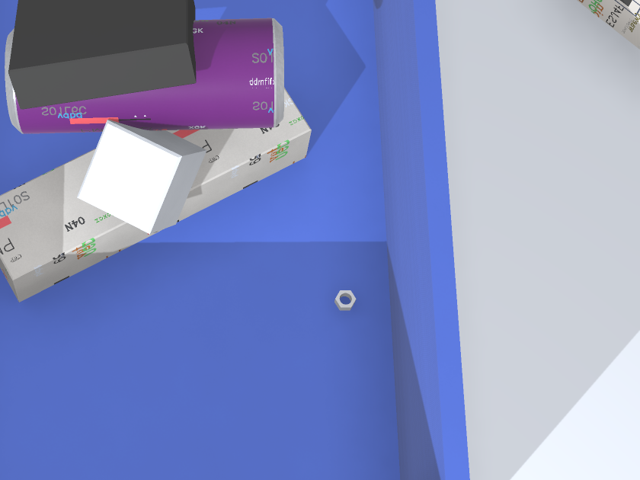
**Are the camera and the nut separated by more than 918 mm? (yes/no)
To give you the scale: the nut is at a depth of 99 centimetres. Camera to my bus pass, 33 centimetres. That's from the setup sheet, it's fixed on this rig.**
Yes

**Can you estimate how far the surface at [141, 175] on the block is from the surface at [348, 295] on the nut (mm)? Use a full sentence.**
Taking depth into account, the surface at [348, 295] on the nut and the surface at [141, 175] on the block are 181 mm apart.

